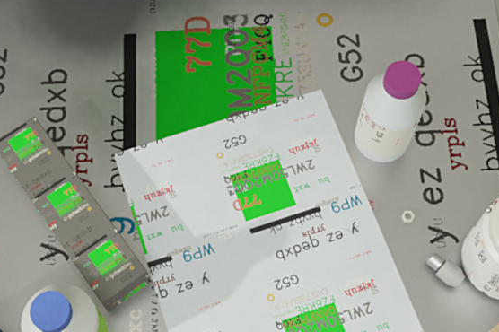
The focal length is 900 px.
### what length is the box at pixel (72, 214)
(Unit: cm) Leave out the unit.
18.6

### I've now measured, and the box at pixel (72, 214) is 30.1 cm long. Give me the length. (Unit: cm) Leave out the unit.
30.1

